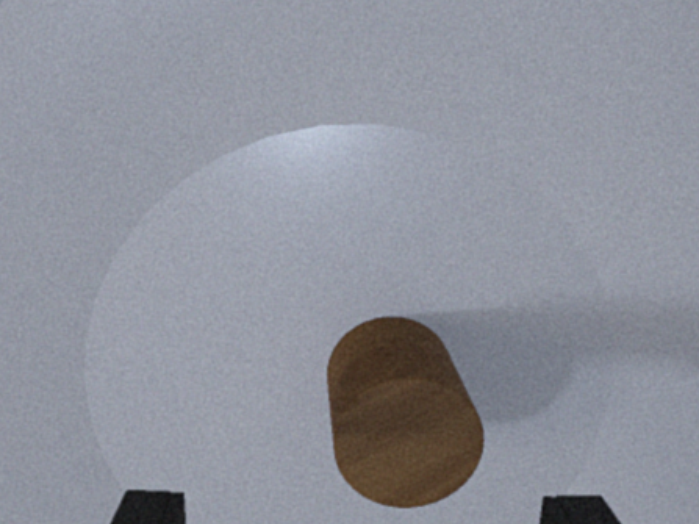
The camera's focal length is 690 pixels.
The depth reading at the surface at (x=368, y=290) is 18.2 centimetres.
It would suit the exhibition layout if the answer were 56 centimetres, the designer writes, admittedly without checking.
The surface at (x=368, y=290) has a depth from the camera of 18.2 centimetres.
